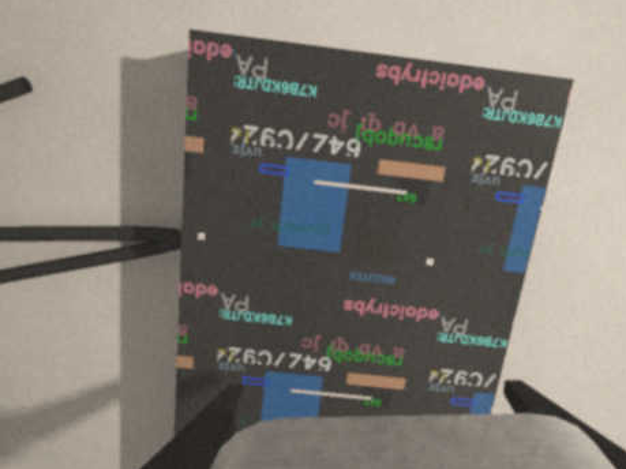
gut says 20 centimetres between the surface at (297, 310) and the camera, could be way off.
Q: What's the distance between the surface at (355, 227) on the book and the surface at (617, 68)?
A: 12.2 centimetres
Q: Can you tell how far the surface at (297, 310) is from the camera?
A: 18.8 centimetres
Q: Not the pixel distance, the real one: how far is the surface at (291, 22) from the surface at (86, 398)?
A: 19.3 centimetres
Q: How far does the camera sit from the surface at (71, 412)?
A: 23 centimetres
